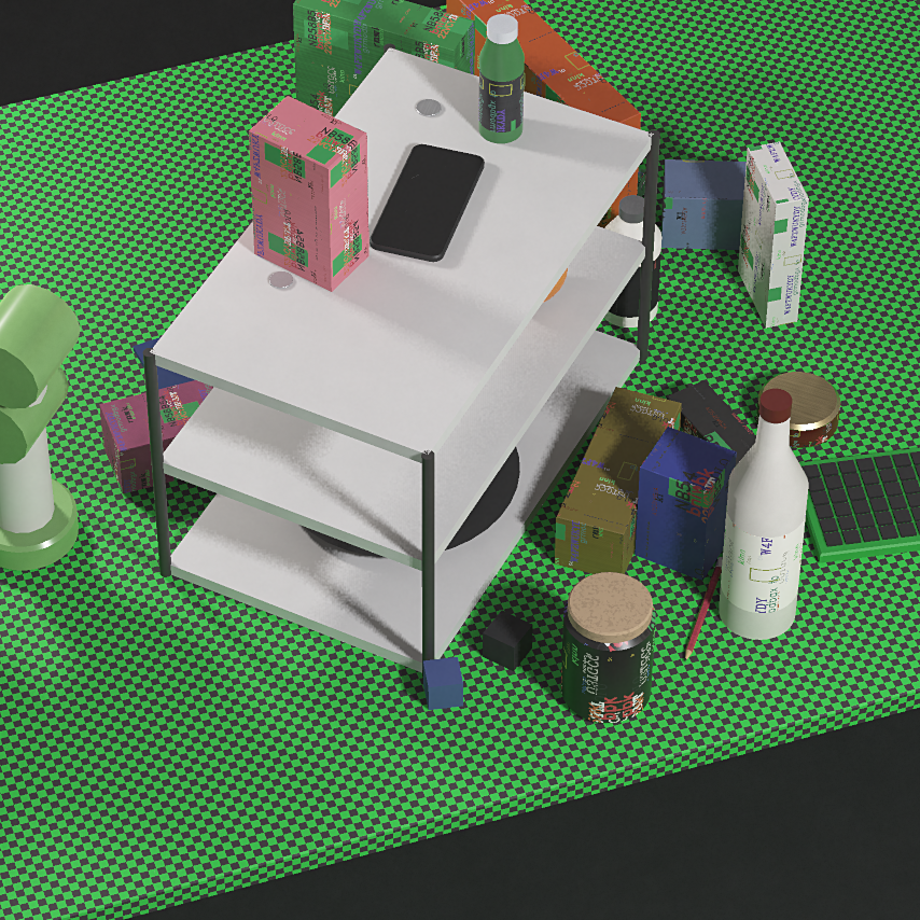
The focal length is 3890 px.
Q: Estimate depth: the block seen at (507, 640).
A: About 12.5 ft.
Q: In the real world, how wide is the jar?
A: About 0.3 ft.
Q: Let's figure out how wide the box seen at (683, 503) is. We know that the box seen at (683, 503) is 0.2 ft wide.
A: 0.2 ft.
